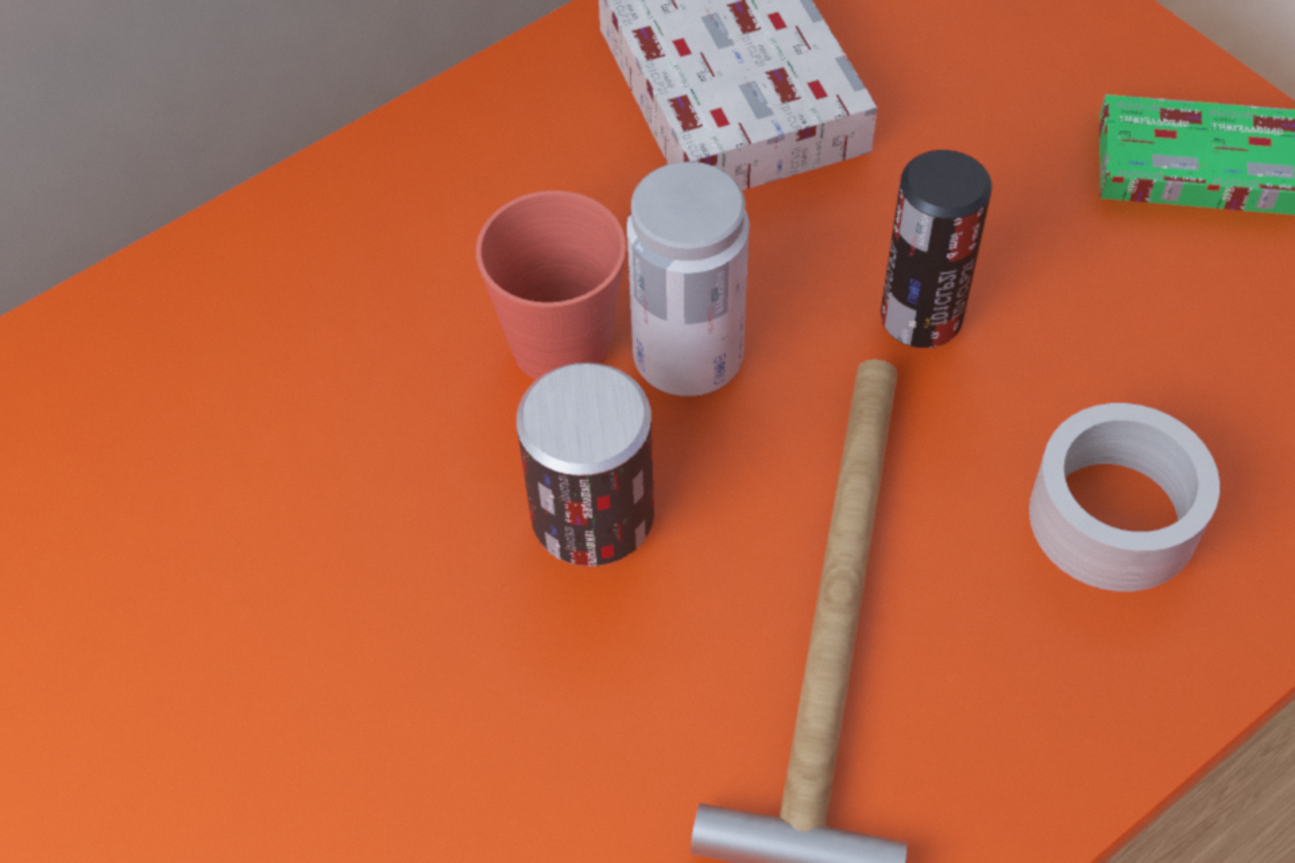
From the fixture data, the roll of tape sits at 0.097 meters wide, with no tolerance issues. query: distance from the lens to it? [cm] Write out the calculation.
True span = 9.7 cm (your figure)
Edges: (1039, 469), (1206, 525)
Span in pixels = sqrt((1206 - 1039)**2 + (525 - 469)**2) = 176 px
Focal length ~ 1720 px
Depth = focal length * true span / span in pixels = 1720 * 9.7 / 176 = 94.8 cm
